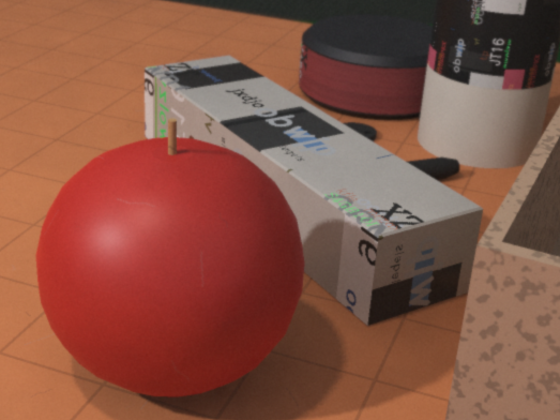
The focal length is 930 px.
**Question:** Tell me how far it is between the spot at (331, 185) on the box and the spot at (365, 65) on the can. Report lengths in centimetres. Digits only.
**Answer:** 15.7

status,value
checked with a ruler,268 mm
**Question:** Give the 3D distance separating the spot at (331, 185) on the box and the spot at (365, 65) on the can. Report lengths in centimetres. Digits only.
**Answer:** 26.8

